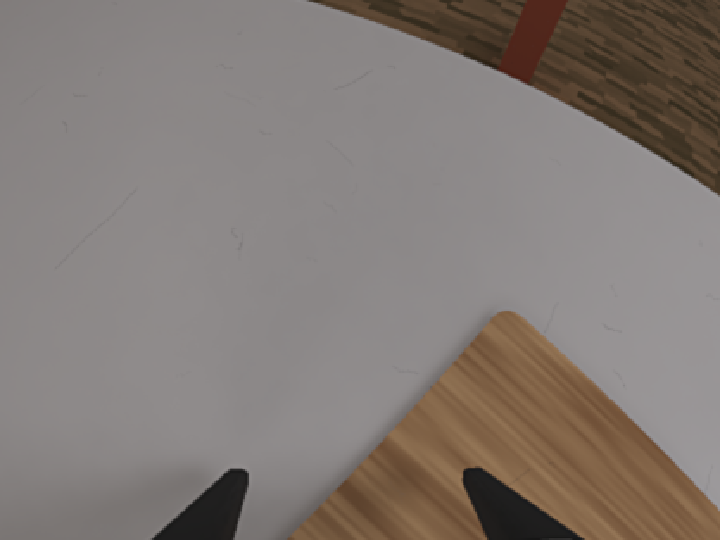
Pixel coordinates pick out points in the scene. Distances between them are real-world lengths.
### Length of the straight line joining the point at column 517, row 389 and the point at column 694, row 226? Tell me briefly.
Around 184 millimetres.

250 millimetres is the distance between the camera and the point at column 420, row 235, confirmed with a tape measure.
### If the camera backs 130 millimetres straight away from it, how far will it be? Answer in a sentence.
Going by the figure you gave, it's 380 millimetres.

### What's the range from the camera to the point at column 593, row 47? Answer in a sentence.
That's 1949 millimetres.

